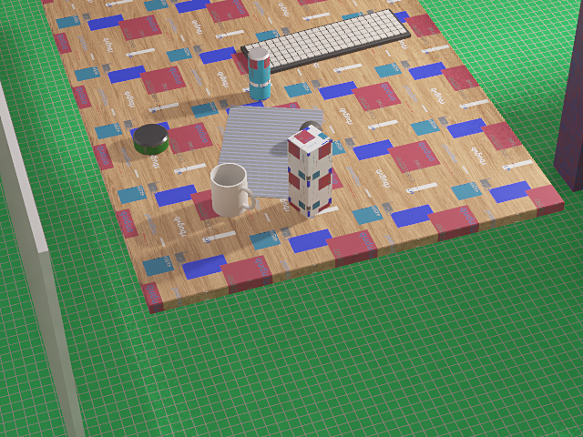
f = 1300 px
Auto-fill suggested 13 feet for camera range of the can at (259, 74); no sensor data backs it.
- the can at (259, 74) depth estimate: 10 feet
